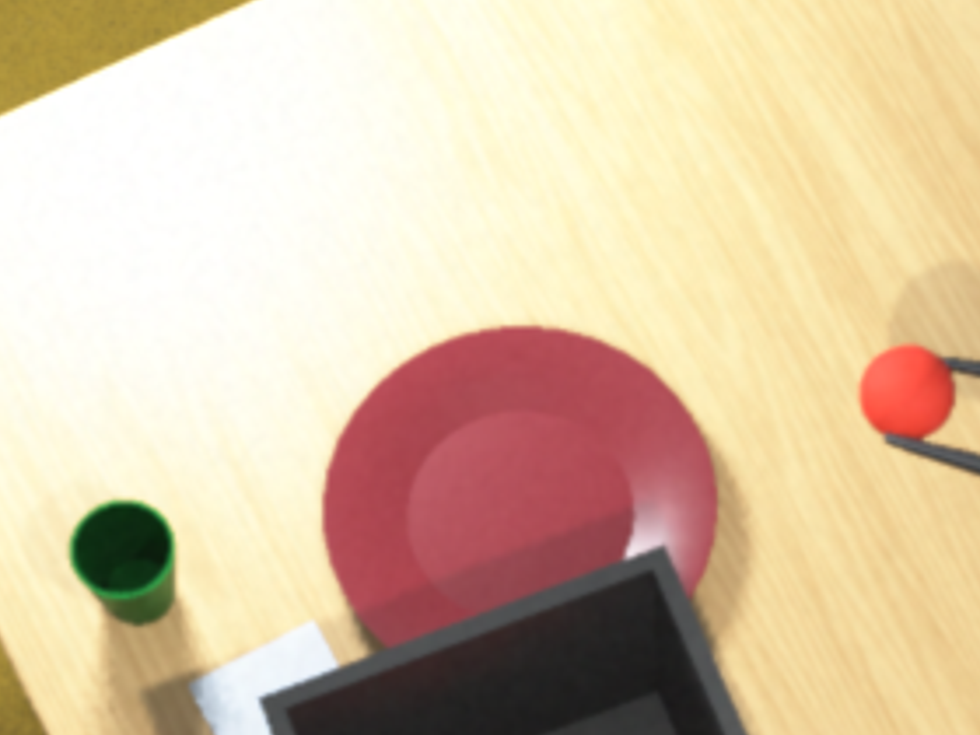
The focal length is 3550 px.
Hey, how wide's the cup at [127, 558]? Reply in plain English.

8 centimetres, roughly.

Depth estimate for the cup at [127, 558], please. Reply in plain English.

That's 236 centimetres.

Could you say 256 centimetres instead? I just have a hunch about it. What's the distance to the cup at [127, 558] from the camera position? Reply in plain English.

Close to 236 centimetres.

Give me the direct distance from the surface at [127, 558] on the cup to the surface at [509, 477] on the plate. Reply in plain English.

About 26 centimetres, straight-line.

